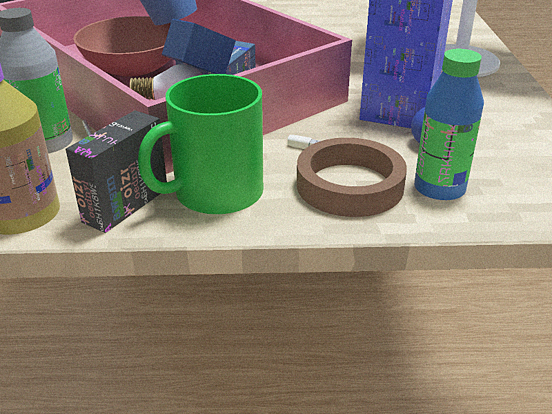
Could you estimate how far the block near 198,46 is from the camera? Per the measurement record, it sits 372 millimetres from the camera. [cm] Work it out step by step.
Distance from the camera ≈ 37.2 cm, as given
So the depth is 37.2 cm.
